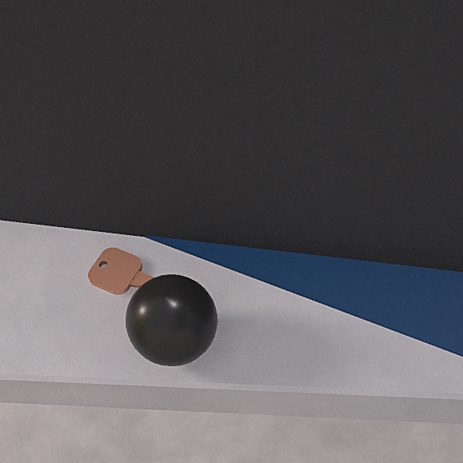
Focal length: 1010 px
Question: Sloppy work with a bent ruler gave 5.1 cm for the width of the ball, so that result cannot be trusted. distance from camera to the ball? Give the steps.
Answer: True size ≈ 3.8 cm
Opposite edges: (125, 320), (217, 320)
Size in pixels = 217 - 125 = 92 px
Depth = focal length * true size / size in pixels = 1010 * 3.8 / 92 = 41.7 cm
